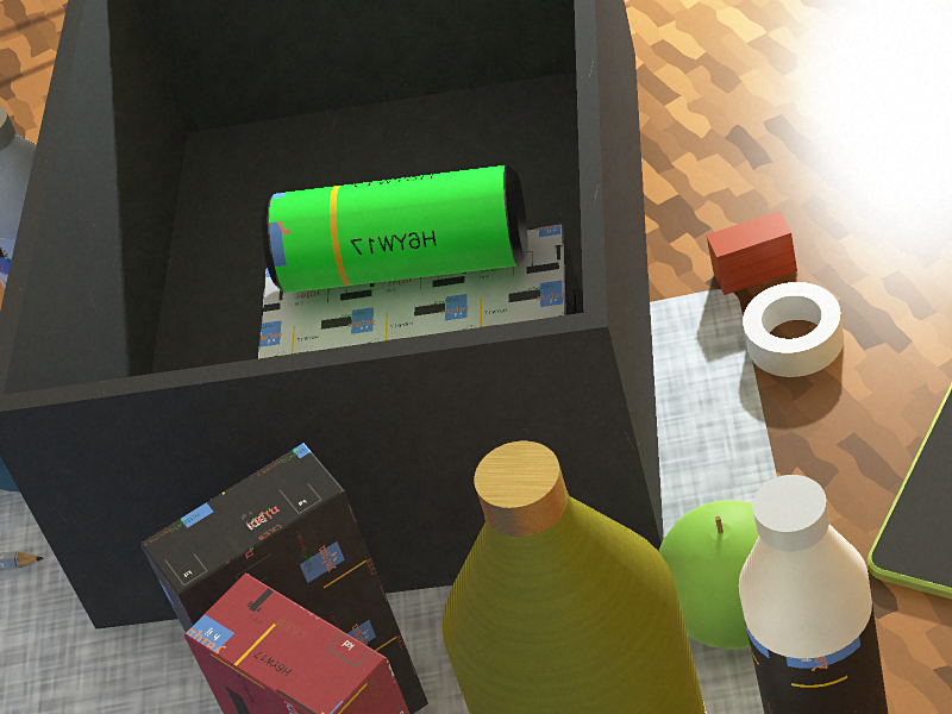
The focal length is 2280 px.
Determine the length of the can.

138 mm.

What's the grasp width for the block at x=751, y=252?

45 mm.

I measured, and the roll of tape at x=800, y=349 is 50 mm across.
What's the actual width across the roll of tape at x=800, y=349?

50 mm.

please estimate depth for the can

1166 mm.

